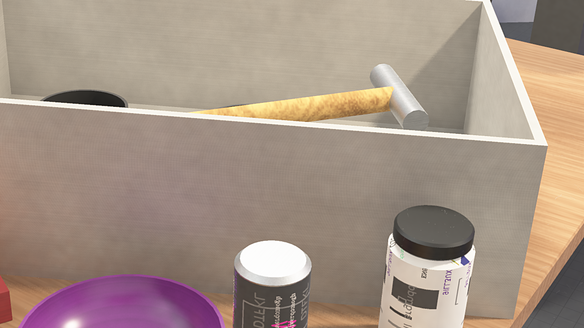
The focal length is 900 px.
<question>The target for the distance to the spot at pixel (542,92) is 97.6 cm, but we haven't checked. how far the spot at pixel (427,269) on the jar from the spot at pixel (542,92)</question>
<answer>approximately 67.3 cm</answer>
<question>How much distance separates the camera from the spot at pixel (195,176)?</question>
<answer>approximately 75.1 cm</answer>
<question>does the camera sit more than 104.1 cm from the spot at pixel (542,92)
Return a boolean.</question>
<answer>true</answer>
